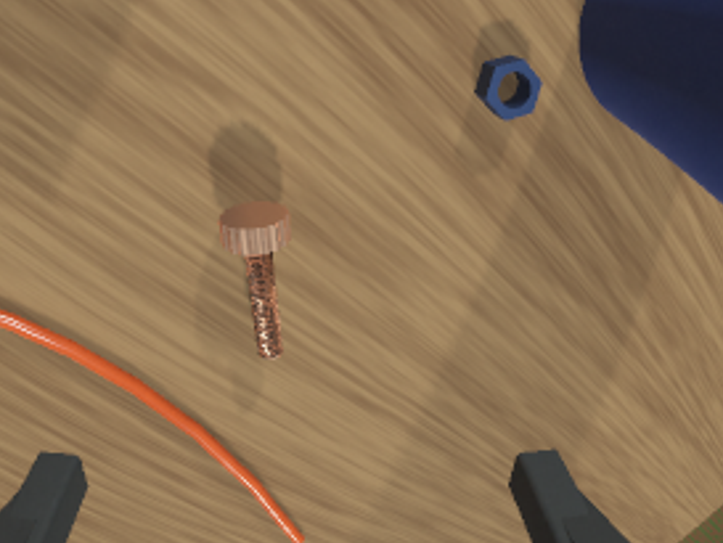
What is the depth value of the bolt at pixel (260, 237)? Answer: 150 mm
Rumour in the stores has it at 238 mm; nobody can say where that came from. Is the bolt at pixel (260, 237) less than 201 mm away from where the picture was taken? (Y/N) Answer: Y
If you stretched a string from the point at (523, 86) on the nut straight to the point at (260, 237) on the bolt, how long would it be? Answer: 87 mm
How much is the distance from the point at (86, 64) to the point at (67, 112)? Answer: 14 mm
